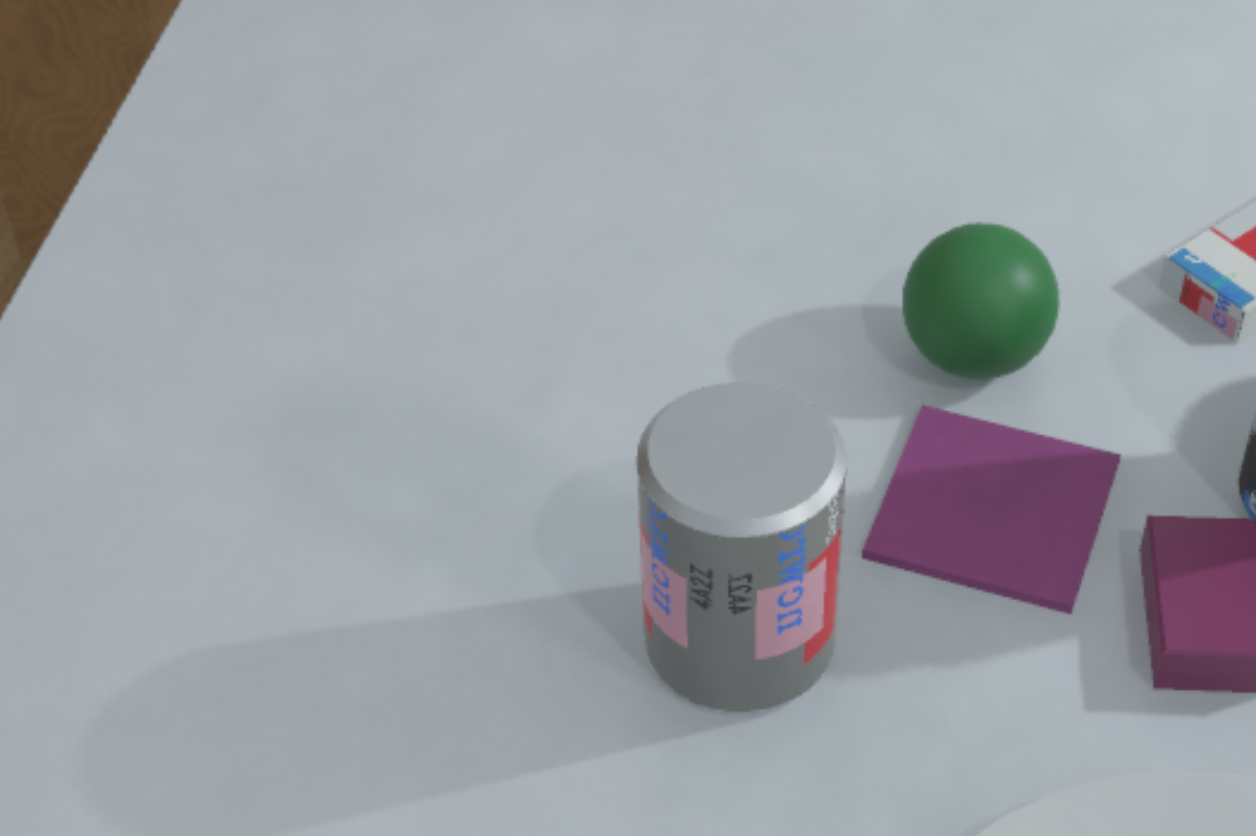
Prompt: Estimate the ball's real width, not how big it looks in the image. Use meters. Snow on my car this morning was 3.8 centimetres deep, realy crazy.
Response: Roughly 0.064 metres.

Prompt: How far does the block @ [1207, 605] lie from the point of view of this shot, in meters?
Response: Roughly 0.815 metres.

